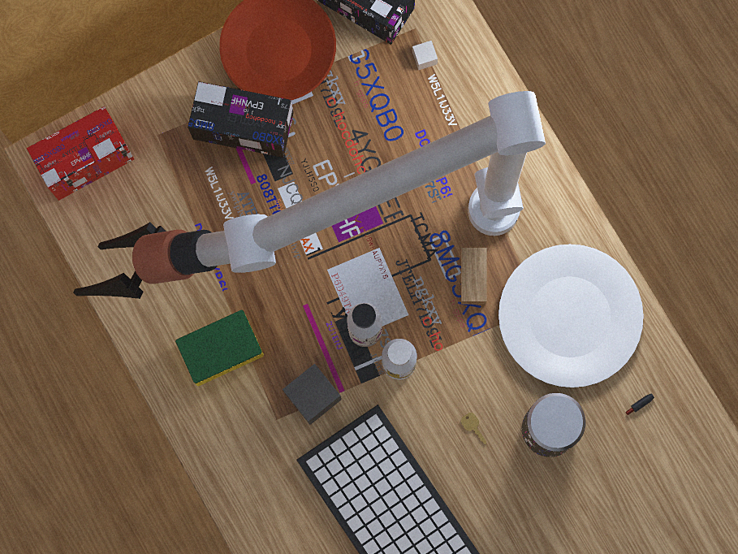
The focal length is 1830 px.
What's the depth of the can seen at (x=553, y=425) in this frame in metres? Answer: around 2.31 metres
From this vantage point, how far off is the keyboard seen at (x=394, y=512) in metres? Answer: around 2.39 metres
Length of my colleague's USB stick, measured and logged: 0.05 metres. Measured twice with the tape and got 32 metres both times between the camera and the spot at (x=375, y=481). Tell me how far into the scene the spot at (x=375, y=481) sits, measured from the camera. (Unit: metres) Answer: About 2.39 metres, going by the photo. Is 32 metres a typo?
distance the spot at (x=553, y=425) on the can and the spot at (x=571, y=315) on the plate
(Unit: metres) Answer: around 0.19 metres
